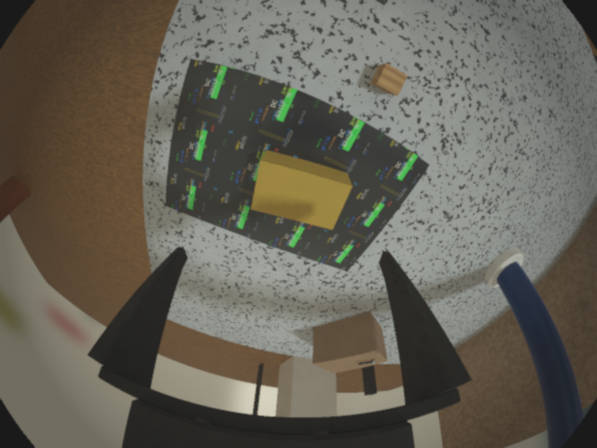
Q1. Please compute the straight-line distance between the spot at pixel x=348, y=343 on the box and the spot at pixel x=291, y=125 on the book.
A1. approx. 330 millimeters

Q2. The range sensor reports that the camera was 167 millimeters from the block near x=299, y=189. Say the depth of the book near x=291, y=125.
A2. approx. 163 millimeters

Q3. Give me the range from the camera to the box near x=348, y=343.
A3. approx. 330 millimeters

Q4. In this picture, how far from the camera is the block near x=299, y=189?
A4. 167 millimeters

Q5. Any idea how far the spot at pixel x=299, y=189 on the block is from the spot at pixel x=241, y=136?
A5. approx. 70 millimeters

